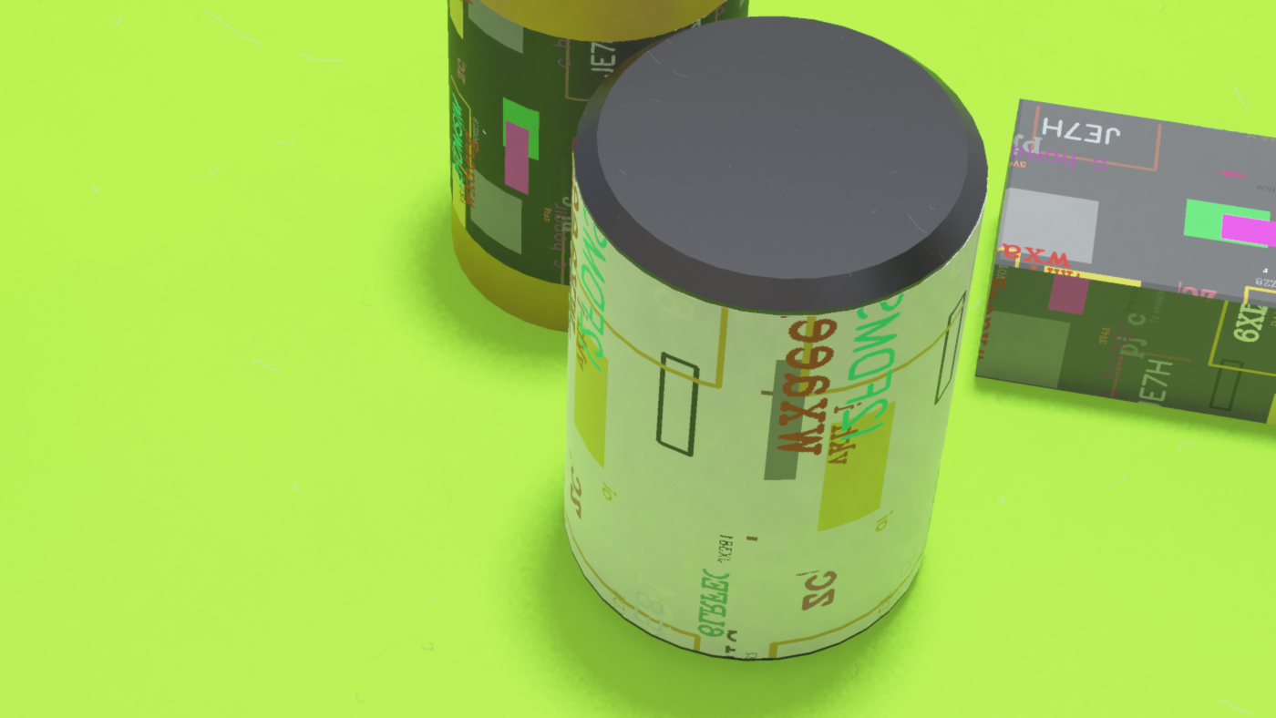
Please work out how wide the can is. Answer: 0.07 metres or so.
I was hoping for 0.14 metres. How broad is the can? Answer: Approximately 0.07 metres.
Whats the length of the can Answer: It's 0.13 metres long.
